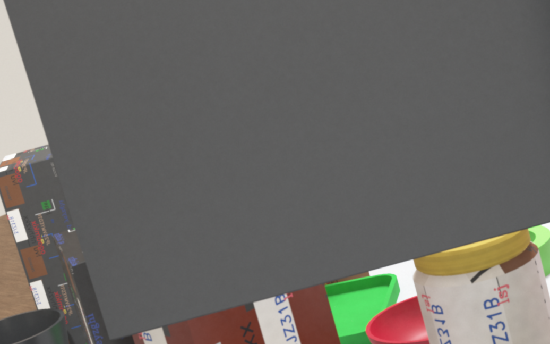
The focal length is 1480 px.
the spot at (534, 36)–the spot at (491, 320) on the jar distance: 20.9 centimetres
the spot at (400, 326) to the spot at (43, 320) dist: 26.9 centimetres
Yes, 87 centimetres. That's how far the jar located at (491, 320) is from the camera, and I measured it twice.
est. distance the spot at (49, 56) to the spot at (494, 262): 29.8 centimetres
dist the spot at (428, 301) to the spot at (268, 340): 11.7 centimetres
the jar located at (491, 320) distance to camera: 87 centimetres
